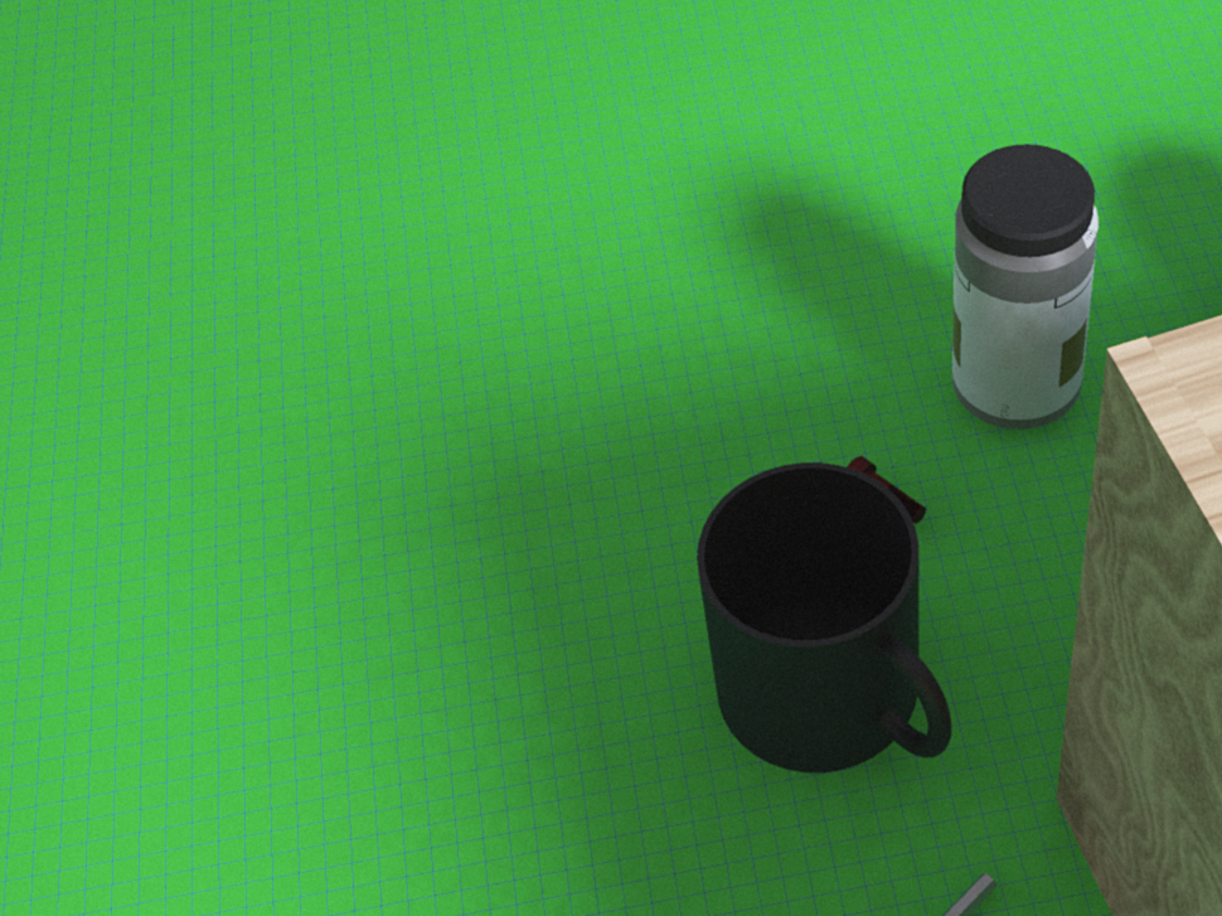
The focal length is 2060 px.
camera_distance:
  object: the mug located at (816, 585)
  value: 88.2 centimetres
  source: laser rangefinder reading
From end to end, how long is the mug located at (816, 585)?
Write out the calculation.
Depth ≈ 88.2 cm (from the question)
Edge pixels: (796, 464), (843, 769)
Span in pixels = √((843 − 796)² + (769 − 464)²) = 309 px
Physical span = depth × span in pixels ÷ focal length = 88.2 × 309 ÷ 2060 = 13.2 cm
